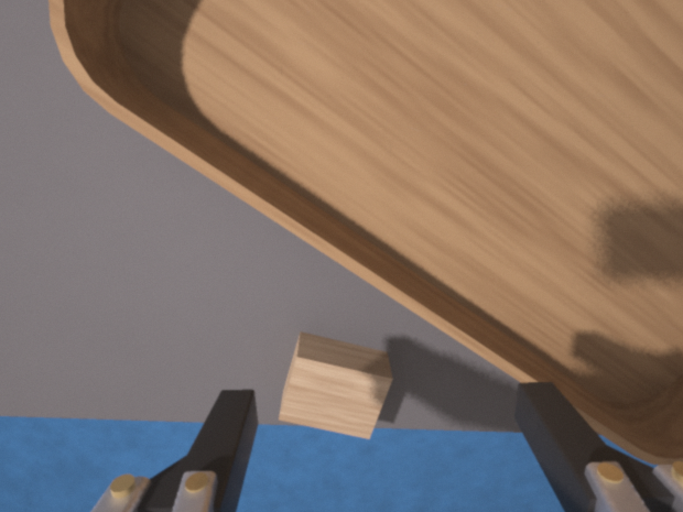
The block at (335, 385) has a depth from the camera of 19.6 cm.
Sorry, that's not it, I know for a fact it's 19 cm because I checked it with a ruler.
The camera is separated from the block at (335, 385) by 19 cm.
